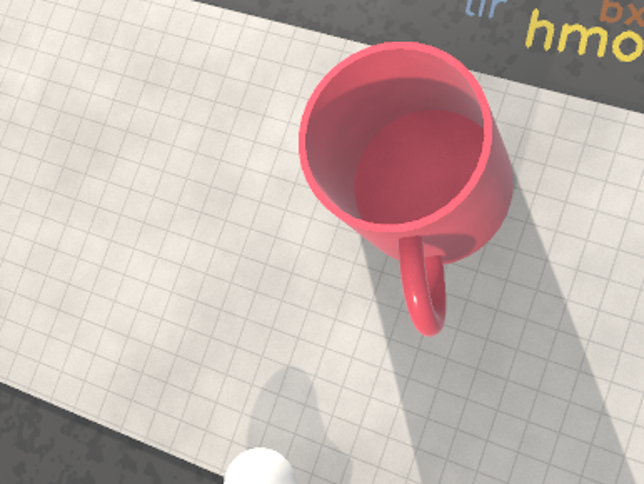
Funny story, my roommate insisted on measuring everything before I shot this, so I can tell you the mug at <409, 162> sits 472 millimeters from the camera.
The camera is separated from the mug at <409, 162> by 472 millimeters.
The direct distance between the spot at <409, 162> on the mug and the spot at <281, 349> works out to 107 millimeters.
